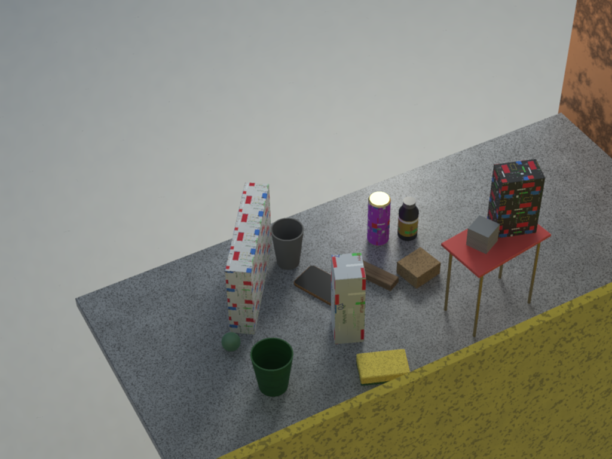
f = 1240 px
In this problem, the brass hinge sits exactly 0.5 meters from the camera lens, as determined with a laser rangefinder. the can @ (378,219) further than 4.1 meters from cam No
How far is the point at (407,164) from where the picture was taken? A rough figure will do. I'd estimate 4.5 meters.
